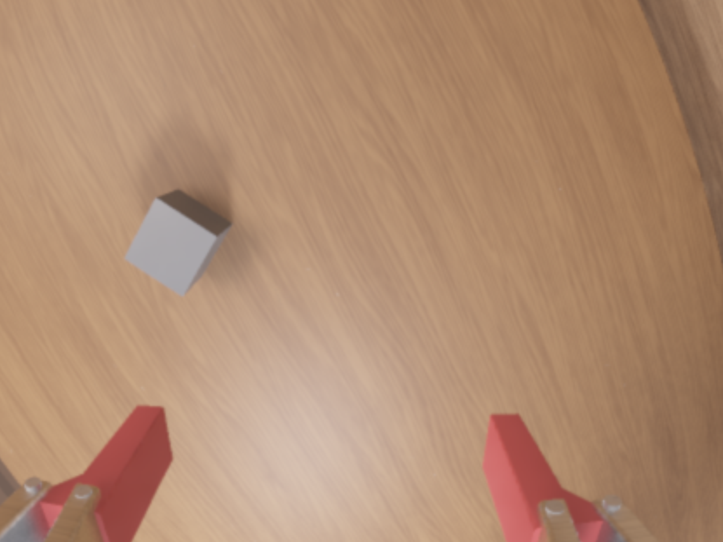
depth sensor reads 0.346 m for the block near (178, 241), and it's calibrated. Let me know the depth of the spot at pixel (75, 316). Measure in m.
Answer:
0.411
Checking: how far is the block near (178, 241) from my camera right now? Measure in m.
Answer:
0.346
